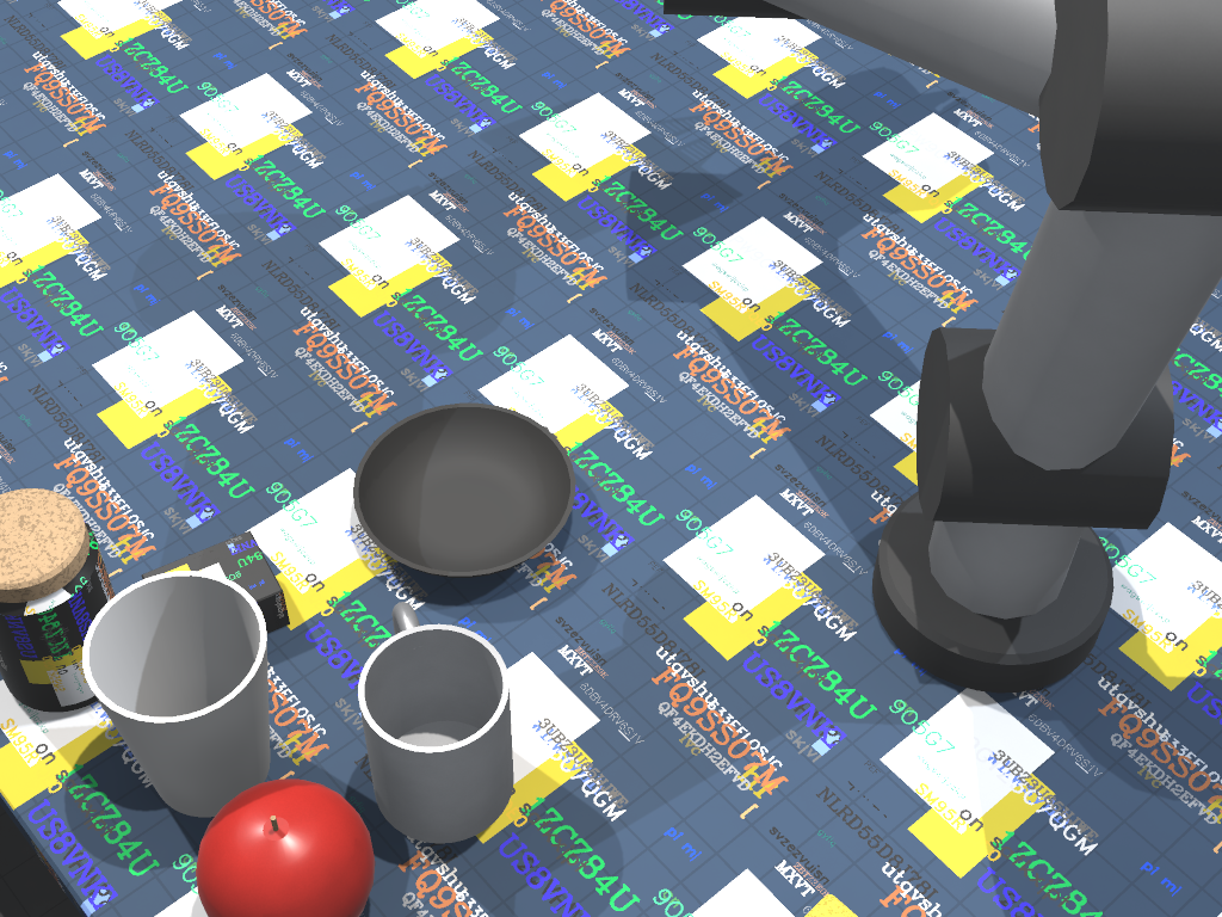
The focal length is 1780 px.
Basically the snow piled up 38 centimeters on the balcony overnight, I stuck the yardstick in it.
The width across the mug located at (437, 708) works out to 7 centimeters.
